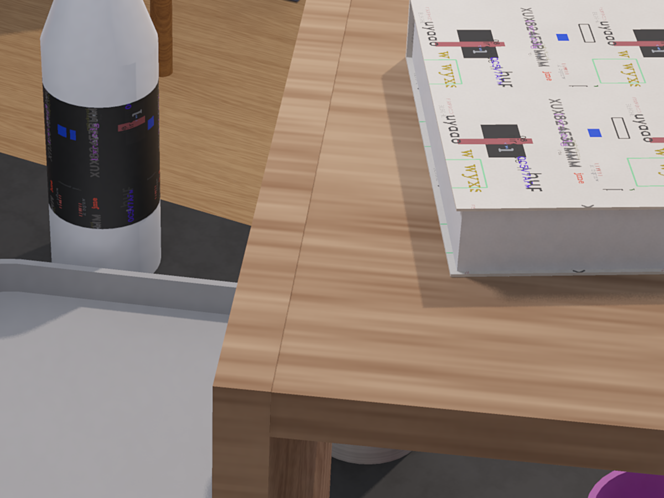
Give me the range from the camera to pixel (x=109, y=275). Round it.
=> 42in.
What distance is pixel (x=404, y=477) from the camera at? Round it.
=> 38in.
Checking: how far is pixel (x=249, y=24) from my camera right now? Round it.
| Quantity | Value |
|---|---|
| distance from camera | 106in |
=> 106in.
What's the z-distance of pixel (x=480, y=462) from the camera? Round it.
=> 39in.
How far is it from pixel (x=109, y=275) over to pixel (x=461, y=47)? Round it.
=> 18in.
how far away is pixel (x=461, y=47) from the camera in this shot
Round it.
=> 26in.
